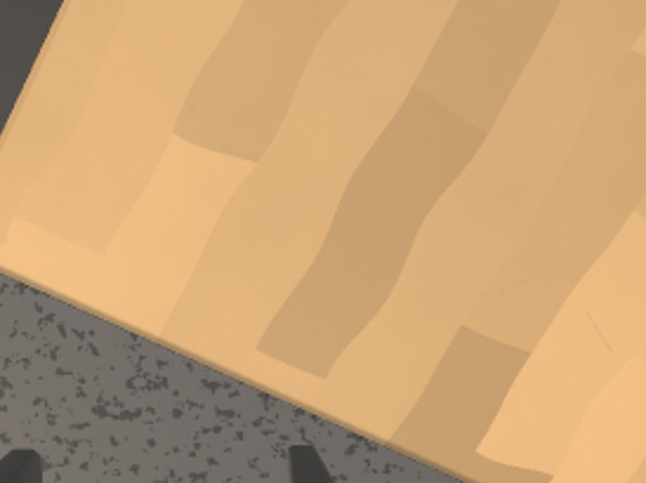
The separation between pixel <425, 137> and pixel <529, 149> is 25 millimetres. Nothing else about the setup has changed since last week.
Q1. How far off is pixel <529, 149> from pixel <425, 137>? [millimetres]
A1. Using the given value, 25 millimetres.

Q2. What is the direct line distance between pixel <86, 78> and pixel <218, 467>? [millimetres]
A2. Straight line: 101 millimetres.

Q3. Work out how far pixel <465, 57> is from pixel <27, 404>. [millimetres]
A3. I get 134 millimetres.

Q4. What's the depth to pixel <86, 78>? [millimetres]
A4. 183 millimetres from the camera.

